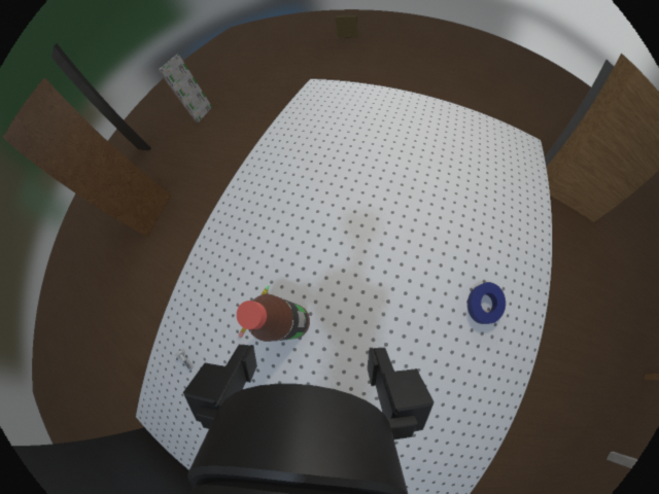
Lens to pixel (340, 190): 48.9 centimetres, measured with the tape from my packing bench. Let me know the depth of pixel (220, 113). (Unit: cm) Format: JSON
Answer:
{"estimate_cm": 189.8}
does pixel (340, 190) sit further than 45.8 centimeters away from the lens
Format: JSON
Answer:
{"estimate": true}
